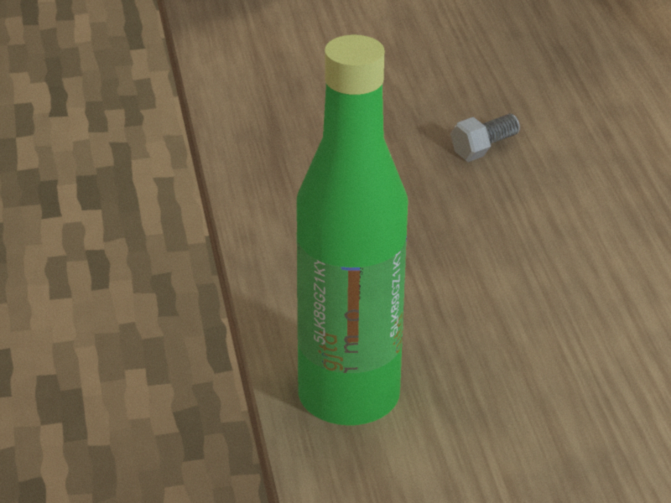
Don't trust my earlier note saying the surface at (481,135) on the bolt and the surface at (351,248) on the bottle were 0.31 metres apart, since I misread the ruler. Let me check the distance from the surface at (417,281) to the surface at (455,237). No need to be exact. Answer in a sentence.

Measured in 3D, the distance from the surface at (417,281) to the surface at (455,237) is 0.05 metres.

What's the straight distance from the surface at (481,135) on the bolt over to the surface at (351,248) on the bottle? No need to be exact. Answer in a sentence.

As the crow flies, the surface at (481,135) on the bolt to the surface at (351,248) on the bottle is 0.3 metres.

